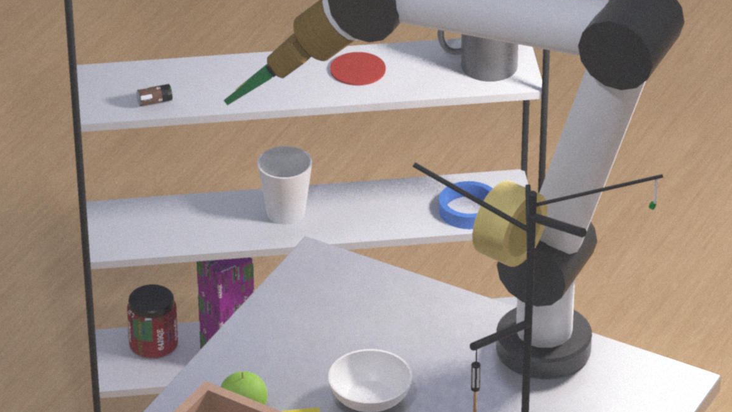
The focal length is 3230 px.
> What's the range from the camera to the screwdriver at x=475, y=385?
411 cm
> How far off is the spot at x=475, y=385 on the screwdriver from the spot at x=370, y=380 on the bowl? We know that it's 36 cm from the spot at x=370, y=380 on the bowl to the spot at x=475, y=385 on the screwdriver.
36 cm
